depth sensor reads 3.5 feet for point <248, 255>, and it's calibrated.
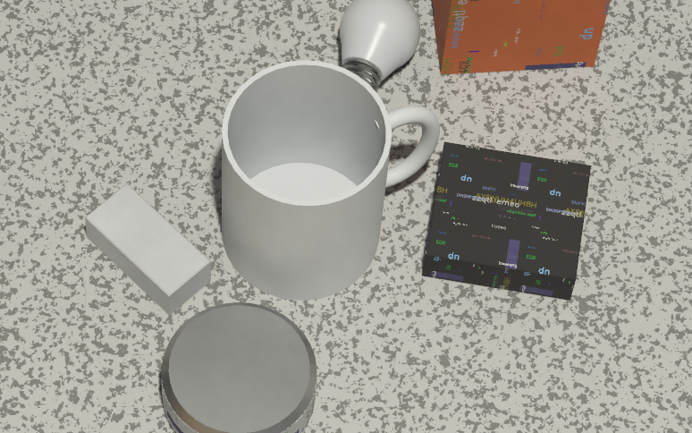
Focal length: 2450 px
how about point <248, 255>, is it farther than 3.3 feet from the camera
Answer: Yep
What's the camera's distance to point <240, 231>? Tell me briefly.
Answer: The camera is 3.5 feet from point <240, 231>.
